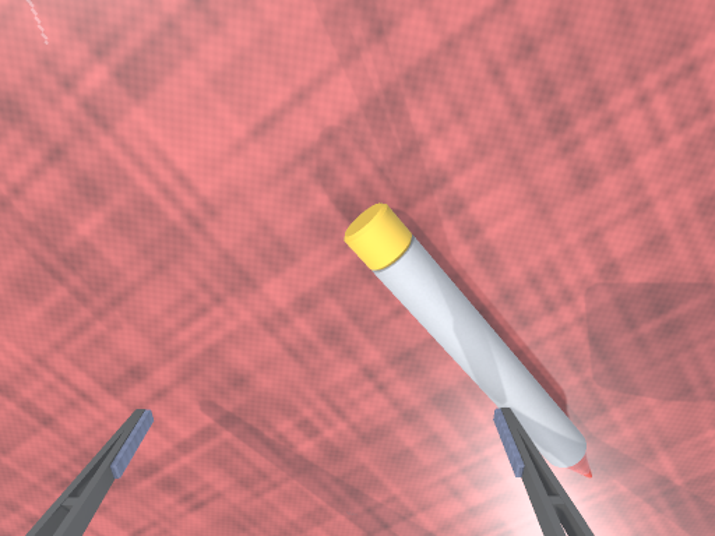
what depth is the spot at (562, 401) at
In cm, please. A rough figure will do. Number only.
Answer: 13
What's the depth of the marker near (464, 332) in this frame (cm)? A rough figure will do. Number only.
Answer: 11
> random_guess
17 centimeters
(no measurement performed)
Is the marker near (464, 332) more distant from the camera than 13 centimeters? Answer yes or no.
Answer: No.
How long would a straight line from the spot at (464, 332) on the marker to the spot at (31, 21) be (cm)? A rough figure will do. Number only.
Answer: 12
